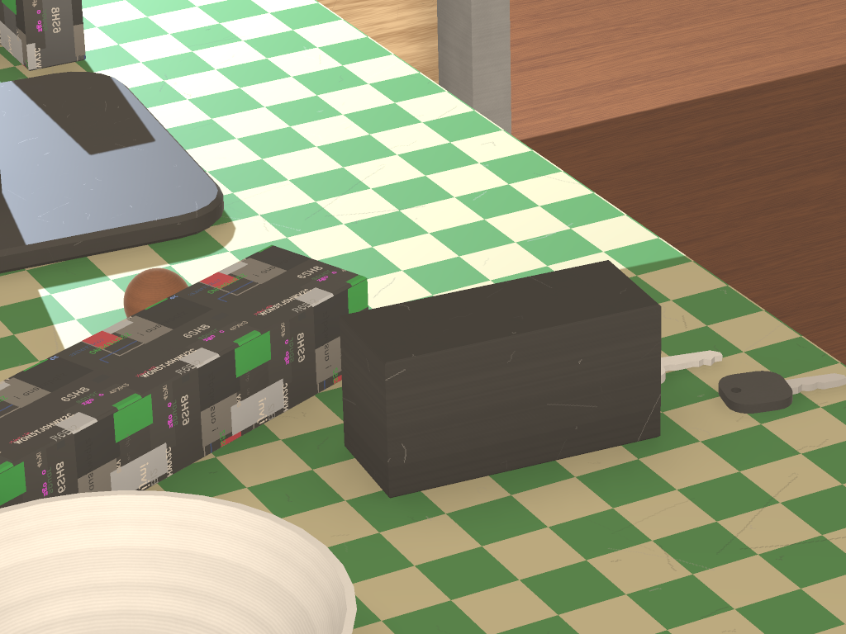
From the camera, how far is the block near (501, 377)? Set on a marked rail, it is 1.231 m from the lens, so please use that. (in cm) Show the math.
Depth ≈ 123.1 cm (as stated)
So the depth is 123.1 cm.
